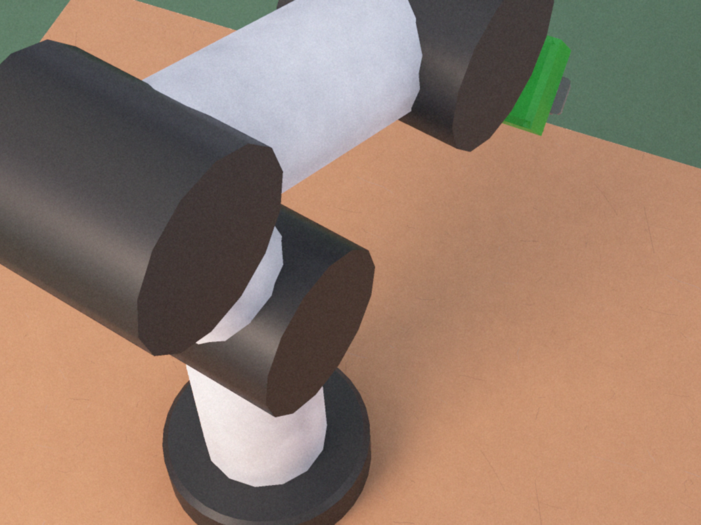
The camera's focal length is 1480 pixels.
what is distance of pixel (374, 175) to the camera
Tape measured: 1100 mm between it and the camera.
1100 mm

